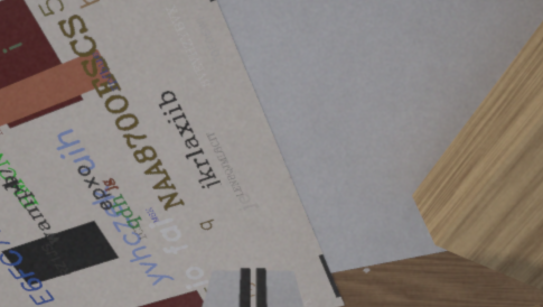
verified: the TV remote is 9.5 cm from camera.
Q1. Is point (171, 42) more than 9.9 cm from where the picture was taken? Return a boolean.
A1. true

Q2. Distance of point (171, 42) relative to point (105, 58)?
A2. I get 2.1 cm.

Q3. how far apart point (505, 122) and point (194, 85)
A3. 9 cm

